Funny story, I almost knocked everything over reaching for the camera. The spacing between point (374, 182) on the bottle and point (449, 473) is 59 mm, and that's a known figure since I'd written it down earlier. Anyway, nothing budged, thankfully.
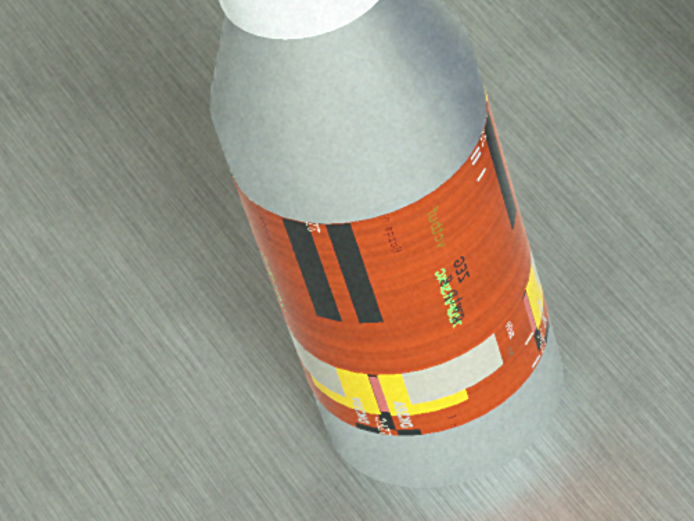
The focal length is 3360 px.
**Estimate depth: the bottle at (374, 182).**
about 438 mm

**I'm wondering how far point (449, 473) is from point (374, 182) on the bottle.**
59 mm

